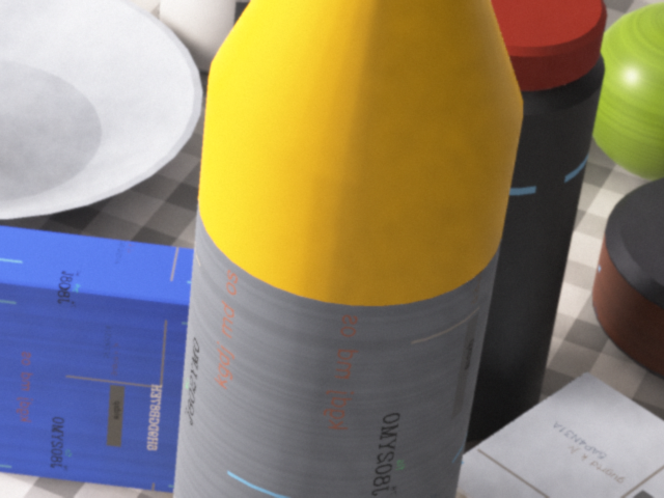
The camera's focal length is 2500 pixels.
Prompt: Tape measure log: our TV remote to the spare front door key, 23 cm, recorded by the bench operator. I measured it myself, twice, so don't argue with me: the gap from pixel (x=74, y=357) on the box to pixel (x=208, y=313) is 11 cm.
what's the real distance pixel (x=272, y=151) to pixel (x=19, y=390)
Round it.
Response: Approx. 18 cm.

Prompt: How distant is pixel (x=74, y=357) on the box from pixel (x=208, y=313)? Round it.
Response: 11 cm.

